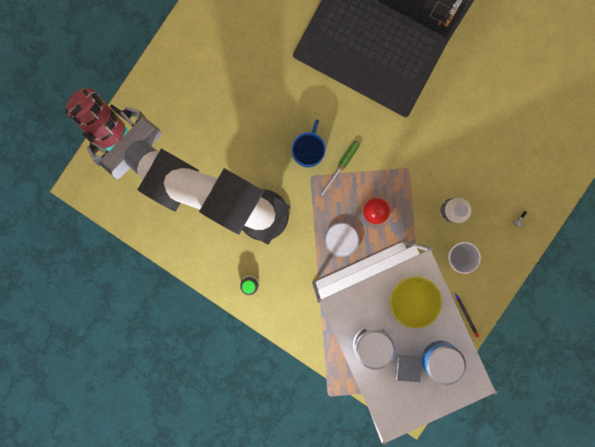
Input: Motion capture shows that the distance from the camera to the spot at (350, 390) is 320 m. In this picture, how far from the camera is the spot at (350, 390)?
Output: It looks closer to 320 cm, so I'd double-check that 320 m.
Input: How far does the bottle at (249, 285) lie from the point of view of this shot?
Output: 306 cm
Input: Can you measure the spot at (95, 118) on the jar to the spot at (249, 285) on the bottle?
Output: 53 cm
